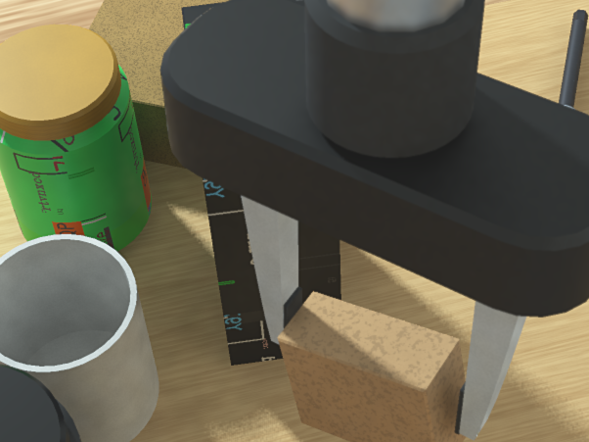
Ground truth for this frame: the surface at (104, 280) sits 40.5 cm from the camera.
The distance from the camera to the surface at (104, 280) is 40.5 cm.
